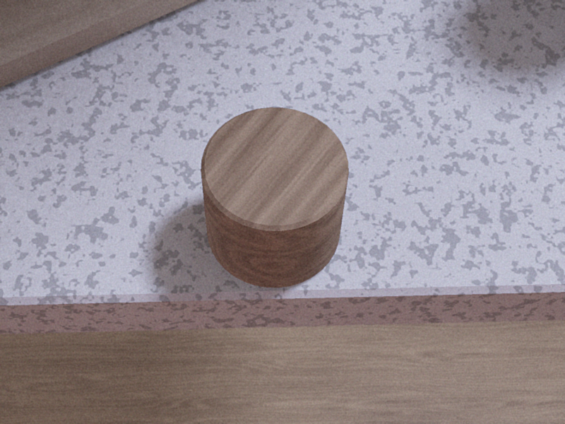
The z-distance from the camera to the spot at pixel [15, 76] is 35 centimetres.
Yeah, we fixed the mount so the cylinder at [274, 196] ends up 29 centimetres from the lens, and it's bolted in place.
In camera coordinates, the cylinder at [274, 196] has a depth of 29 centimetres.
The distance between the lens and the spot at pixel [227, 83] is 36 centimetres.
